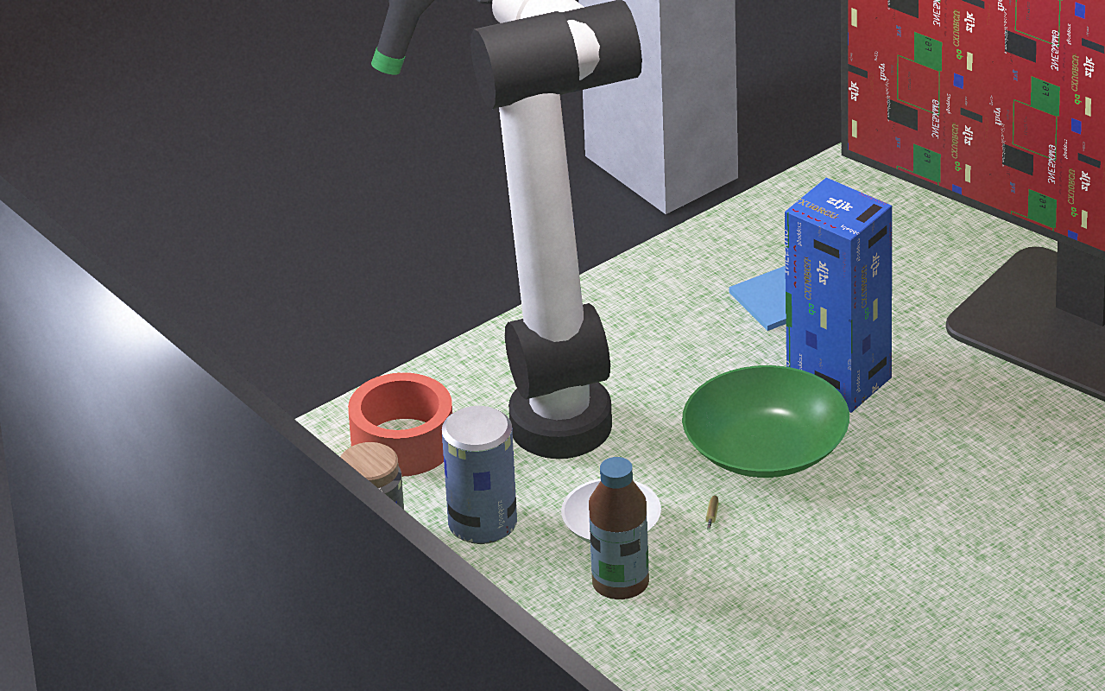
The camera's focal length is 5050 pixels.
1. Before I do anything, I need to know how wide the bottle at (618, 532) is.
0.05 meters
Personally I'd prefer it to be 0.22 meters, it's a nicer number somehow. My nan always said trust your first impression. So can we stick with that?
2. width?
0.05 meters
